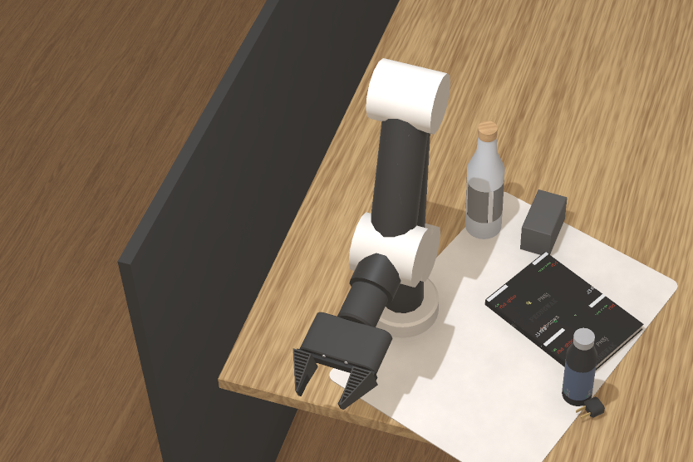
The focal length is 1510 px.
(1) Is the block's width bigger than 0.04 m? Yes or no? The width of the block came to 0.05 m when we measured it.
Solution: Yes
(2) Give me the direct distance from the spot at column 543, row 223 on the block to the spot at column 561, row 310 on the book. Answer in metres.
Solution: 0.13
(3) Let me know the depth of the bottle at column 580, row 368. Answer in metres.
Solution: 1.9
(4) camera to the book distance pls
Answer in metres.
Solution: 2.05
